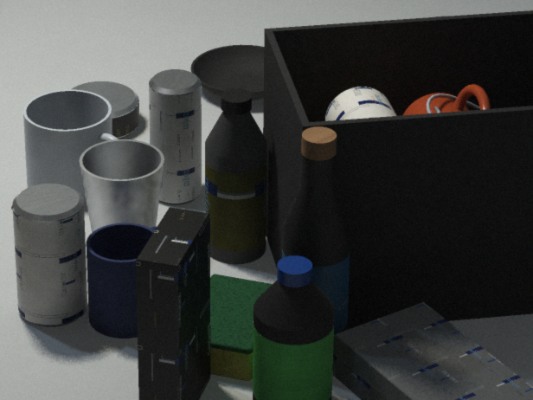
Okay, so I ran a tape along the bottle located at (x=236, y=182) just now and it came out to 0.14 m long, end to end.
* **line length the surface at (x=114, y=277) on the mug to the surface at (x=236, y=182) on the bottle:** 0.14 m
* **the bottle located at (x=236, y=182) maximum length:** 0.14 m
